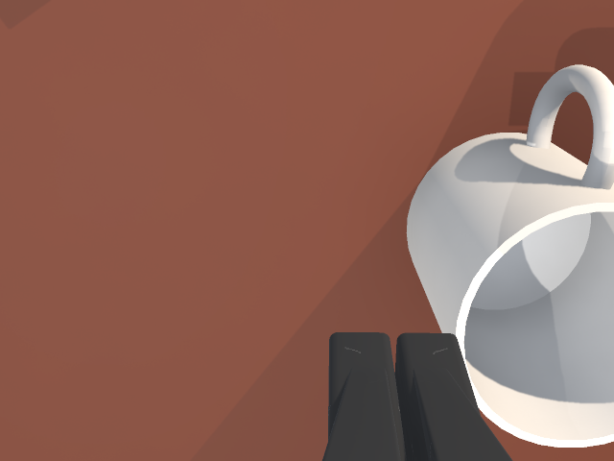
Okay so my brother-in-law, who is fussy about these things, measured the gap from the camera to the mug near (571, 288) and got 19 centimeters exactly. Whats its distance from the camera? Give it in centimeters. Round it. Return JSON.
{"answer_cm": 19}
